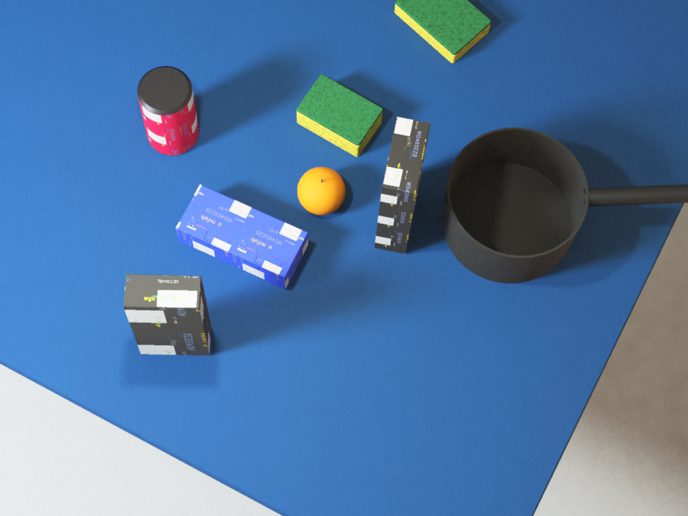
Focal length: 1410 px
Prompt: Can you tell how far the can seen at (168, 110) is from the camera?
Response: 1.68 m or so.

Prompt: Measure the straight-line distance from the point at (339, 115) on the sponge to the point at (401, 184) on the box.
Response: roughly 0.23 m

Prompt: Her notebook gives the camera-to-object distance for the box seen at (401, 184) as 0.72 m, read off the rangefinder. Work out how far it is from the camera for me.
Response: 0.72 m, as you mentioned.

